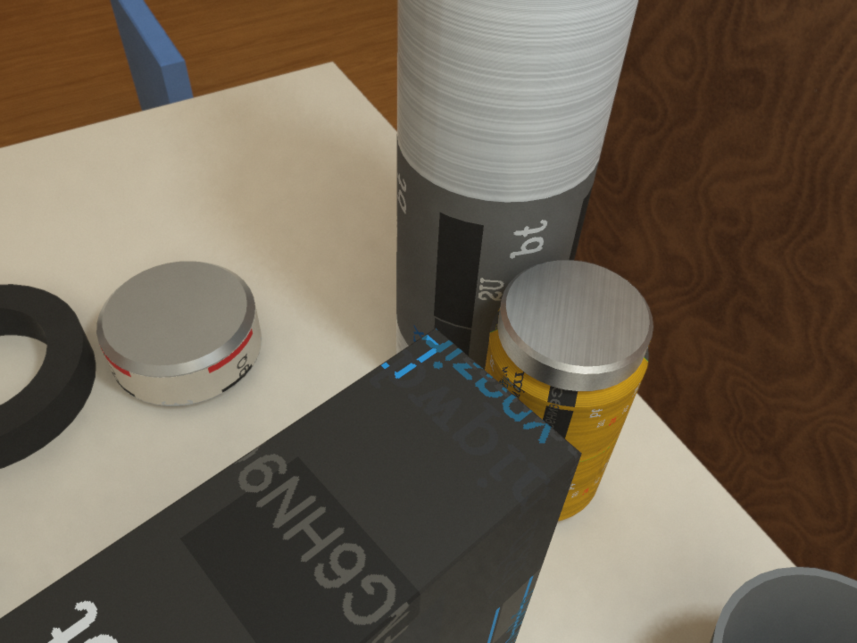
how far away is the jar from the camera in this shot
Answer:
About 28.7 cm
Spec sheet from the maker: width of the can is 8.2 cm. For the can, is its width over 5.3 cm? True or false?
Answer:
True
